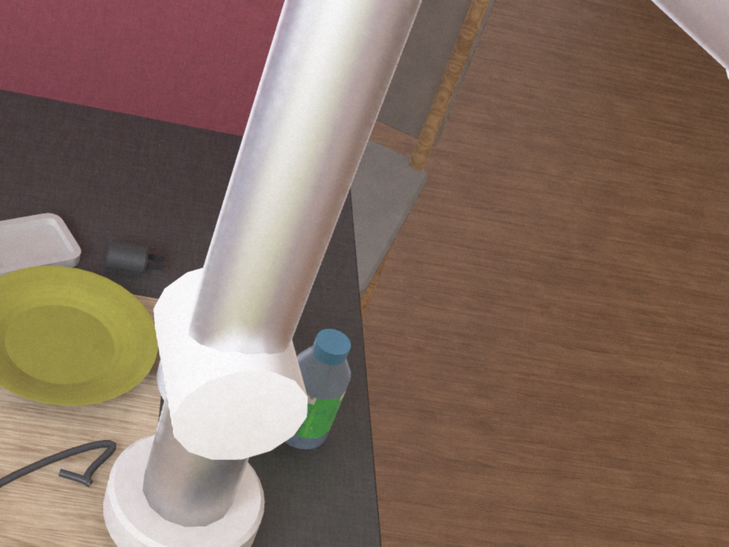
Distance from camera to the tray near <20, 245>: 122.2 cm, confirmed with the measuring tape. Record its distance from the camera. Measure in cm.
122.2 cm
